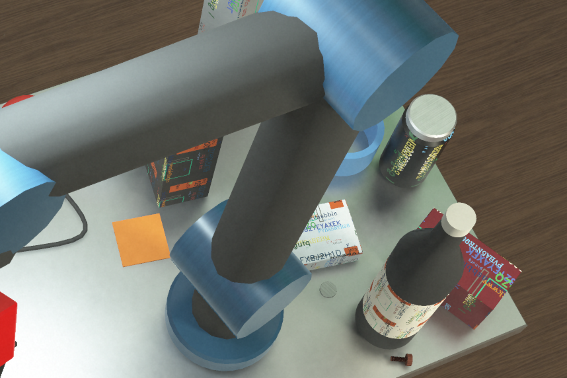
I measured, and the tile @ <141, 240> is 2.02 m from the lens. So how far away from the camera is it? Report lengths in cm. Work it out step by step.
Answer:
Distance from the camera = 202.0 cm, as given
So the depth is 202.0 cm.
